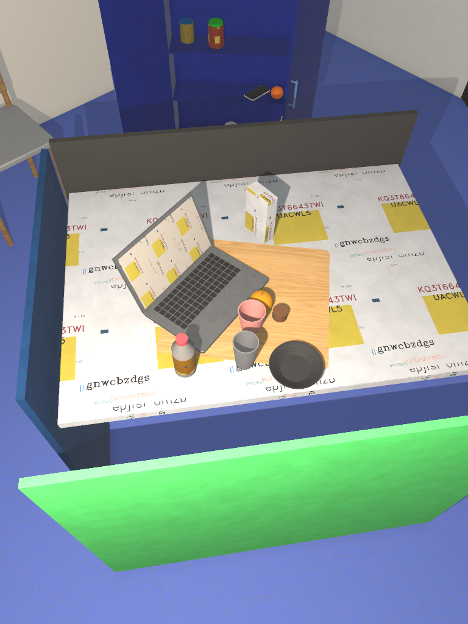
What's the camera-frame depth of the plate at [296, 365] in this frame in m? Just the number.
1.35
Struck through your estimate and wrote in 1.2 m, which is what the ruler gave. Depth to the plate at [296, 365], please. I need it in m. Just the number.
1.2
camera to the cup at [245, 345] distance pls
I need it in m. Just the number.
1.19
